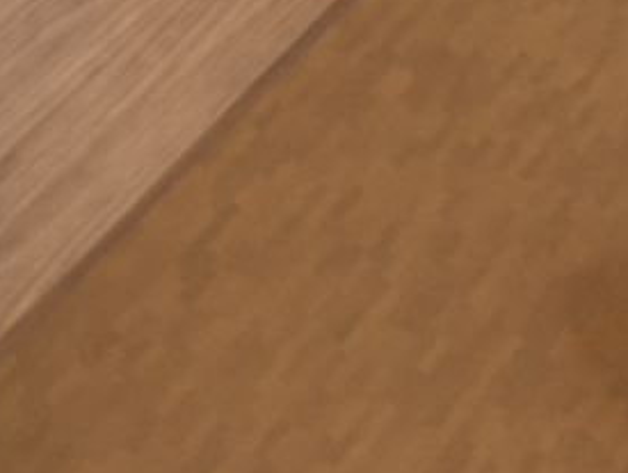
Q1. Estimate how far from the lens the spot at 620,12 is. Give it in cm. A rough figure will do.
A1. Relative to the camera, the spot at 620,12 sits at a depth of 173cm.

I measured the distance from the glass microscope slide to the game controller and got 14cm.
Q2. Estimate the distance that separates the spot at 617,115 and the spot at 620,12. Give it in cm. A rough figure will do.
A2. A string stretched from the spot at 617,115 to the spot at 620,12 would measure 22cm.

